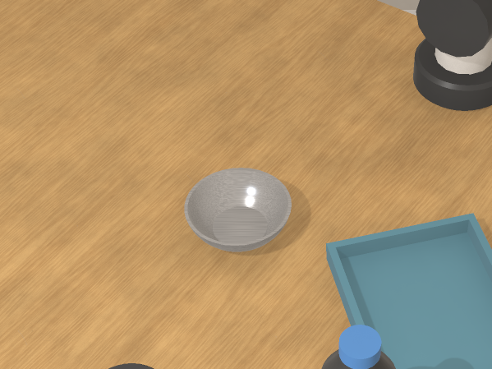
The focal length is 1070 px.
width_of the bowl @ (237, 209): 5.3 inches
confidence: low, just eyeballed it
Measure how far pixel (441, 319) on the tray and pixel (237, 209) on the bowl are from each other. 9 inches
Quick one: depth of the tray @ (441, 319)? 37 inches
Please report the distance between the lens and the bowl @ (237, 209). 40.5 inches
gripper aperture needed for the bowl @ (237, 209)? 3.9 inches
